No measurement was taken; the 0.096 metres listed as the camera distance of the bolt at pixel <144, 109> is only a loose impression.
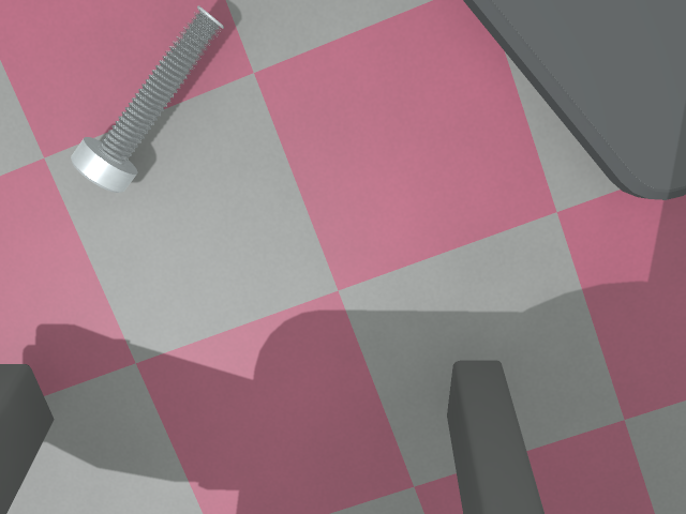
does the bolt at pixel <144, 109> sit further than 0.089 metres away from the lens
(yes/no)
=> yes
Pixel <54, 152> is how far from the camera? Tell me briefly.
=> 0.121 metres.
